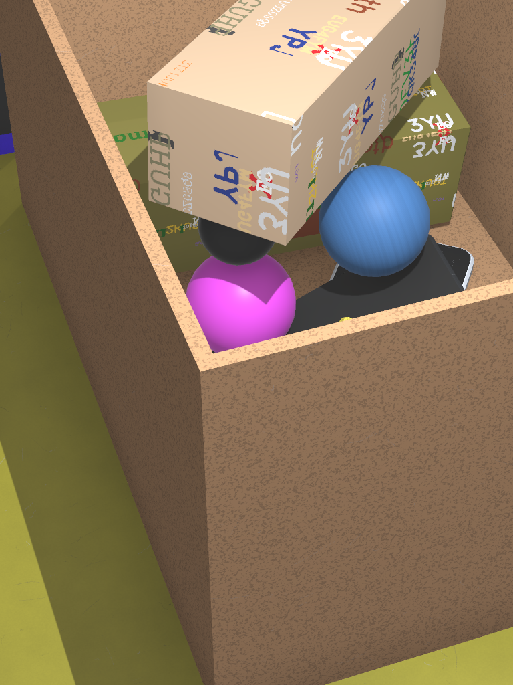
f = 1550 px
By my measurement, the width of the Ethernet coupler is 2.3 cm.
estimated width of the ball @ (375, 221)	5.4 cm
